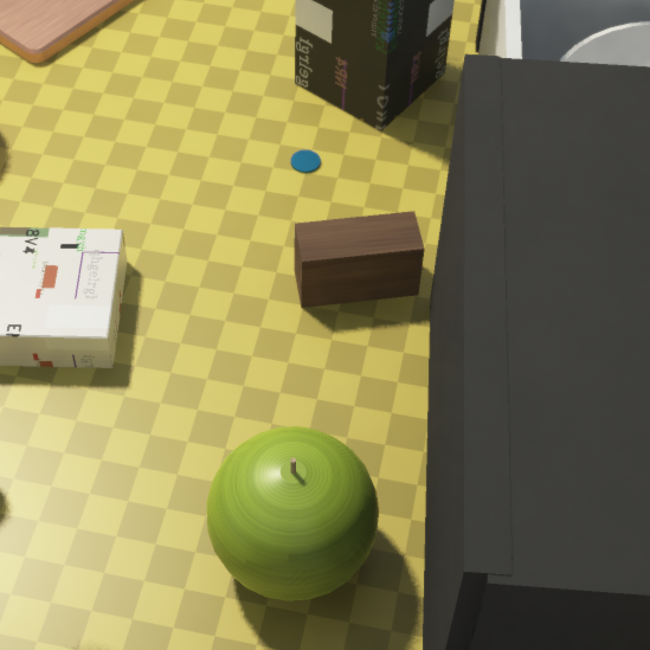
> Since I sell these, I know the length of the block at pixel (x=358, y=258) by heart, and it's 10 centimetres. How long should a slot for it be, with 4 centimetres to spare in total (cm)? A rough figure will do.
14
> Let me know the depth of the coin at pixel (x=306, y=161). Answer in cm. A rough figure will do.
115
